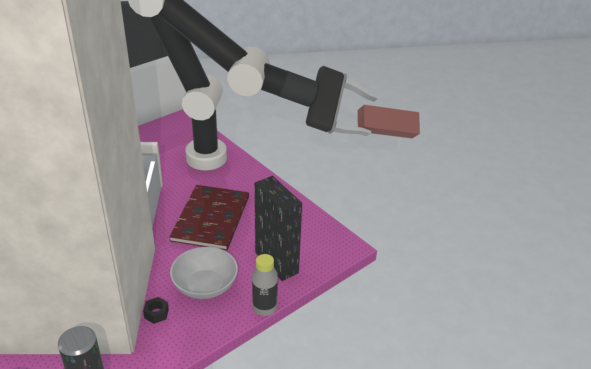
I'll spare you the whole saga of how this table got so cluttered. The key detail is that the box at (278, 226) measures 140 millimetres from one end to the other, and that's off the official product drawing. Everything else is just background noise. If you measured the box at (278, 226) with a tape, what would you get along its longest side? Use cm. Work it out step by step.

Physical size ≈ 14.0 cm, as given
Answer: 14.0 cm
